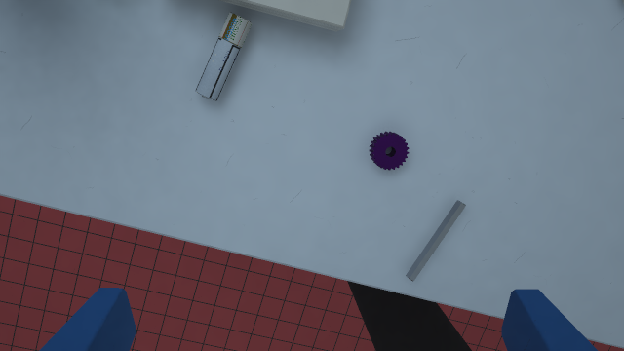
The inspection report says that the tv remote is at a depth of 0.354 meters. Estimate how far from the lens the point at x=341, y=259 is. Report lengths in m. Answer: 0.329
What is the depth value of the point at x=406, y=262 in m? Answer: 0.335
